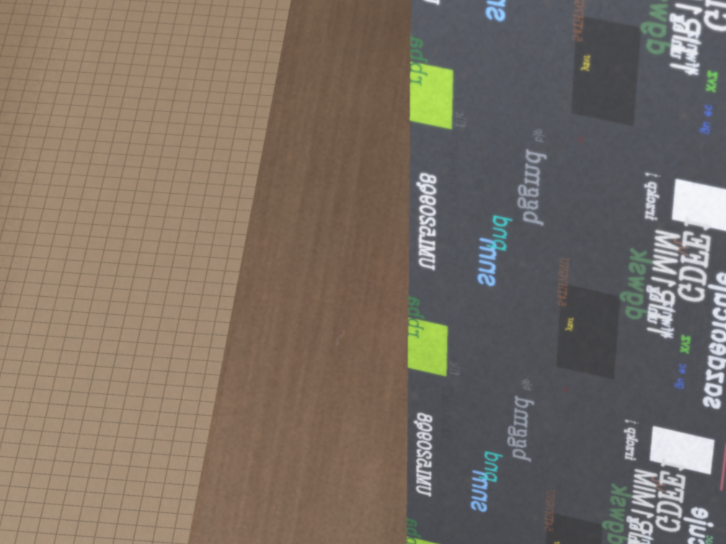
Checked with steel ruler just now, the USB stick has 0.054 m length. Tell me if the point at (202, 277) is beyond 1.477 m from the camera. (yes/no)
yes
